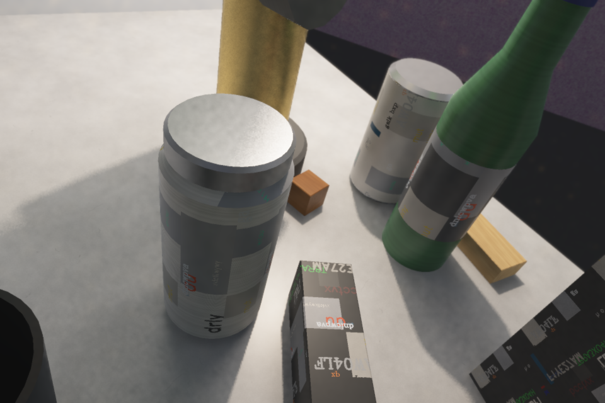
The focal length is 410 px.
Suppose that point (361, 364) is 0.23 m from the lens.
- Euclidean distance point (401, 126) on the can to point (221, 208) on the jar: 0.21 m
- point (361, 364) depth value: 0.23 m
